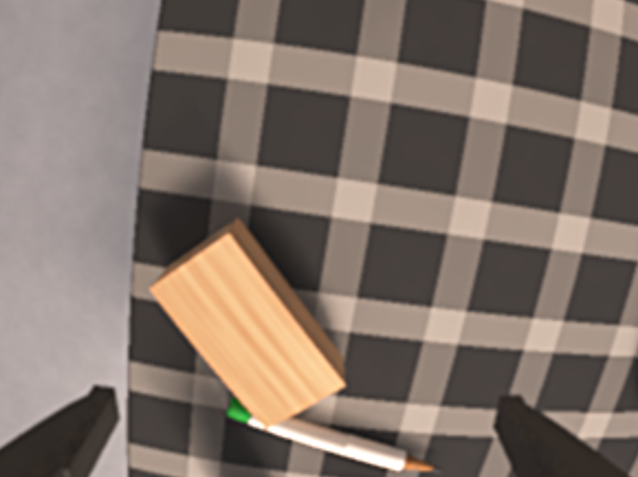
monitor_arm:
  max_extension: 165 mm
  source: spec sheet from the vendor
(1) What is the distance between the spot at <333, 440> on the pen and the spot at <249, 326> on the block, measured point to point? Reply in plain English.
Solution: A string stretched from the spot at <333, 440> on the pen to the spot at <249, 326> on the block would measure 77 mm.
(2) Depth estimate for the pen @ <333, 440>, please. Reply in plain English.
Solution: The distance between the lens and the pen @ <333, 440> is 241 mm.
